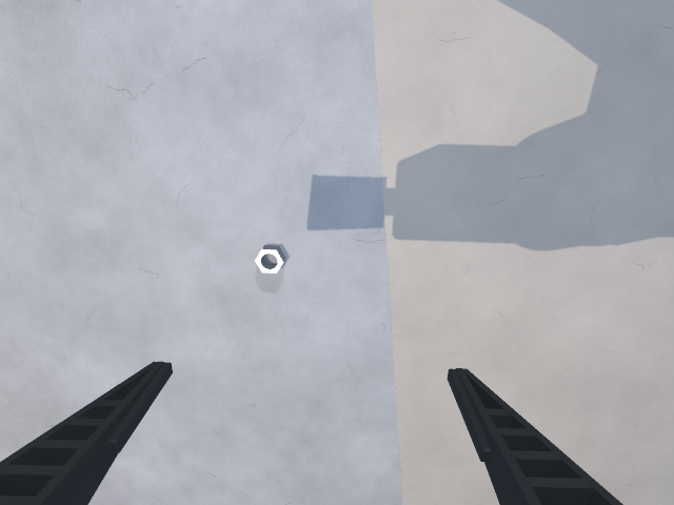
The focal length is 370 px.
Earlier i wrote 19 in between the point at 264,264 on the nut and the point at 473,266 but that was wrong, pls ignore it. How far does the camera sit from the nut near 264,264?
9.4 in

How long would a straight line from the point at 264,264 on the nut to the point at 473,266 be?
5.3 in

